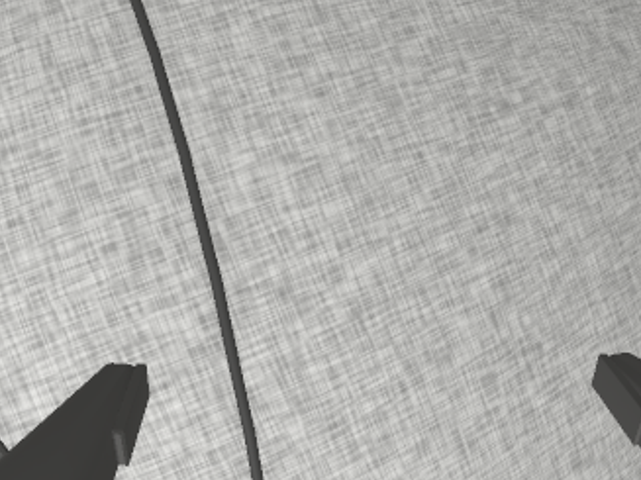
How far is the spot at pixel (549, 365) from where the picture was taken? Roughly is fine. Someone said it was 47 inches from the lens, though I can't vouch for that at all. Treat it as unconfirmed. Seen from the camera, the spot at pixel (549, 365) lies at a depth of 12 inches.
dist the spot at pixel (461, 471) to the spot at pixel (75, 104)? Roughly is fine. The spot at pixel (461, 471) and the spot at pixel (75, 104) are 9 inches apart.
